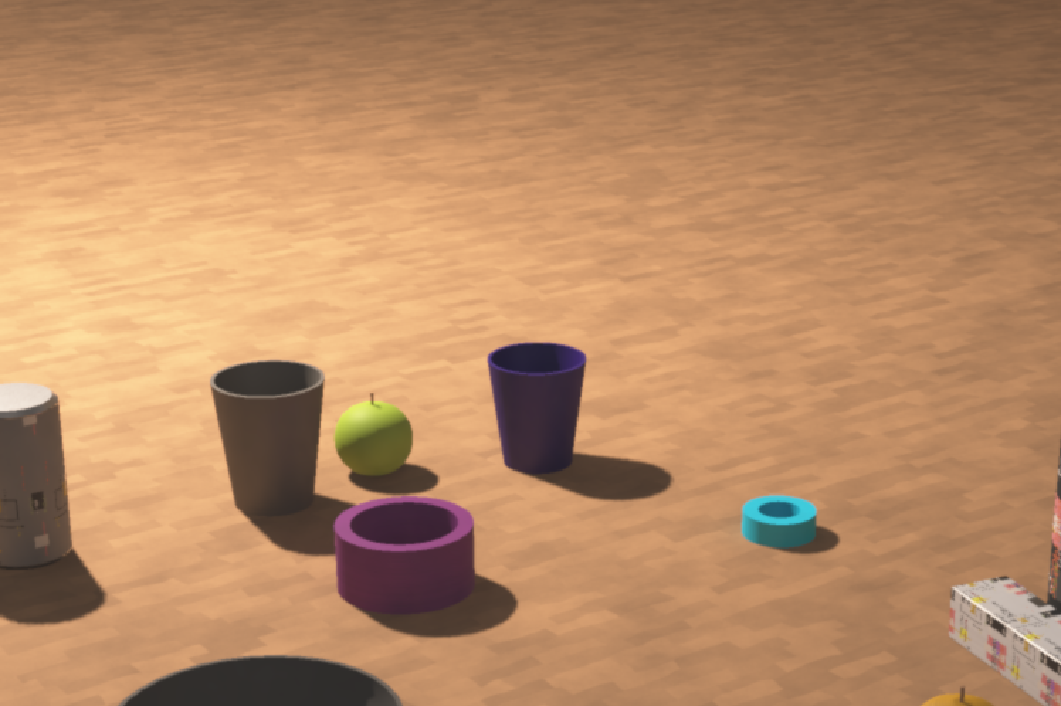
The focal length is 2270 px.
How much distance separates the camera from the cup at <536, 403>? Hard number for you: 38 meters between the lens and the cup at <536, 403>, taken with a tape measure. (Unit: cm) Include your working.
38 meters can't be right, so I'll go by the picture.
Real span ≈ 6.6 cm
Edges: (495, 407), (579, 407)
Span in pixels = 579 - 495 = 84 px
Depth = focal length * real span / span in pixels = 2270 * 6.6 / 84 = 178.4 cm
